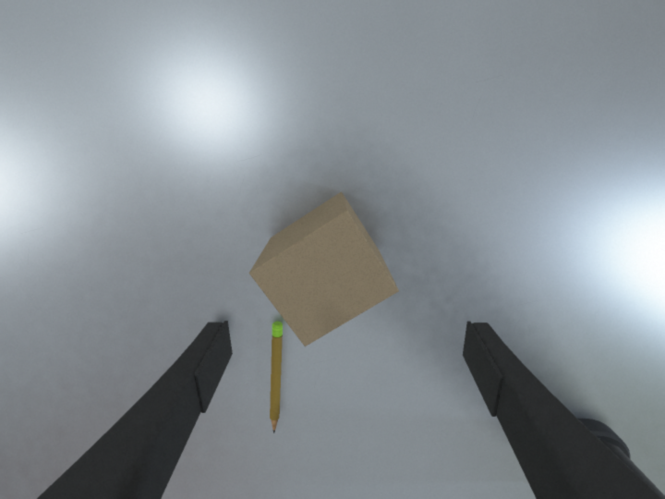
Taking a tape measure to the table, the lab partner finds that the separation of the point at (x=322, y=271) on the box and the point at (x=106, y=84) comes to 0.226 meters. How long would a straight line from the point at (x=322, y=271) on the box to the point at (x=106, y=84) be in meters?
0.226 meters.
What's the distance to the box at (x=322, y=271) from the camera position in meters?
~0.225 meters.
